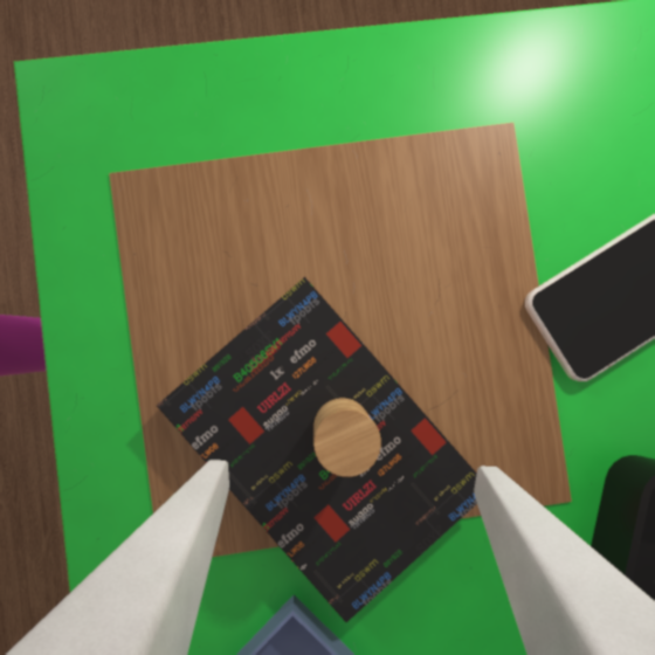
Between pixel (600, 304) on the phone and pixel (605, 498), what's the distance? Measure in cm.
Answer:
approx 13.7 centimeters
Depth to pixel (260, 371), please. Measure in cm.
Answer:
Somewhere near 30.8 centimeters.
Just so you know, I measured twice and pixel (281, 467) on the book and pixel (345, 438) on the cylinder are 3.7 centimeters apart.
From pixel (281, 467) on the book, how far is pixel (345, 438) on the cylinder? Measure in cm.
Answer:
It comes to 3.7 centimeters.
